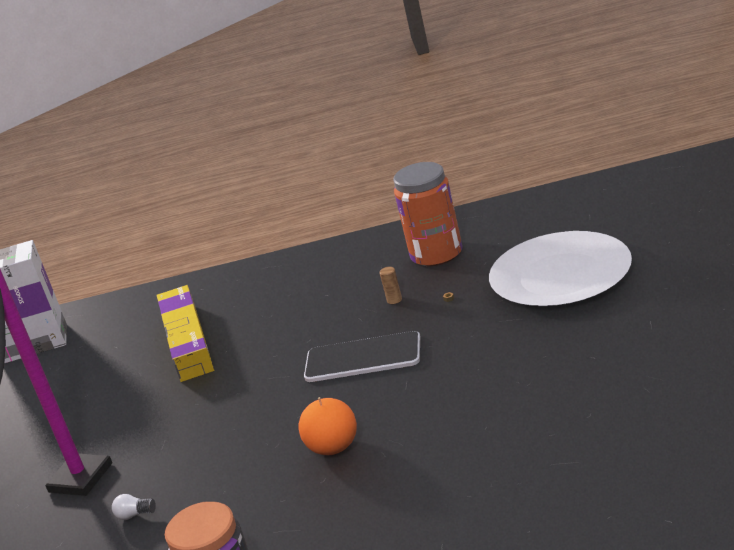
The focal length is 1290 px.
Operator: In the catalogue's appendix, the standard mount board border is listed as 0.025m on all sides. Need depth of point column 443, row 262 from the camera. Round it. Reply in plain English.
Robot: Point column 443, row 262 is at a depth of 1.8m.
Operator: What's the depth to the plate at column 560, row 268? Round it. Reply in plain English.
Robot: The plate at column 560, row 268 sits 1.8m from the camera.
